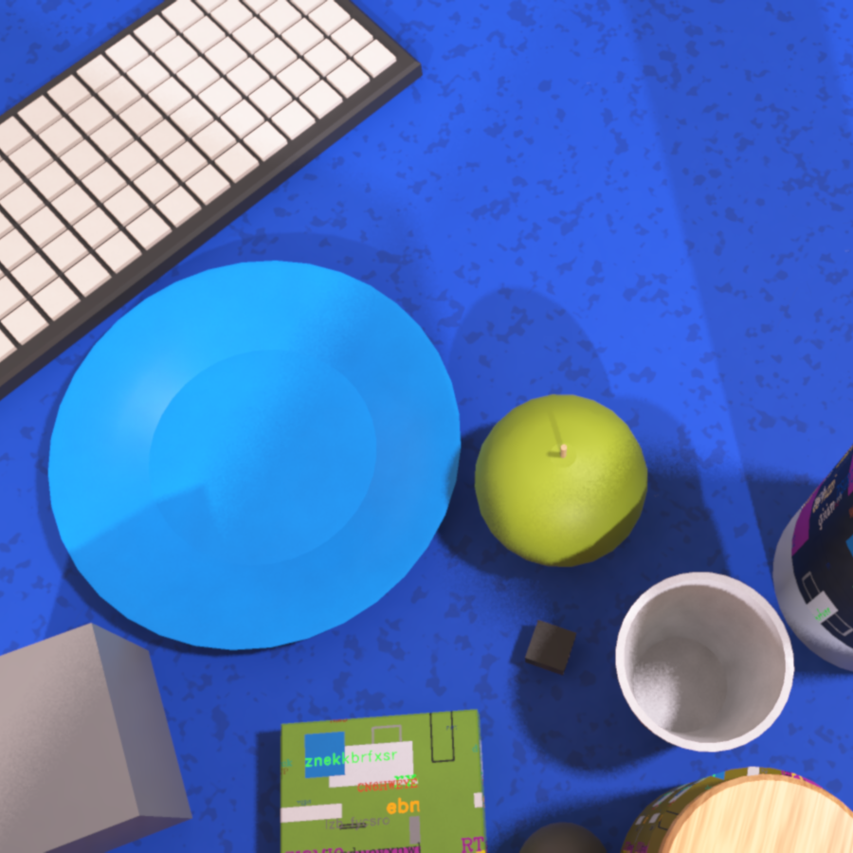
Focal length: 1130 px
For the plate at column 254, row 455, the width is 192 mm.
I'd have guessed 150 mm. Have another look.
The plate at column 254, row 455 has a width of 192 mm.
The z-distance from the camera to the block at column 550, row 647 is 502 mm.
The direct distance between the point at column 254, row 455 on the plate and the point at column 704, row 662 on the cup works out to 234 mm.
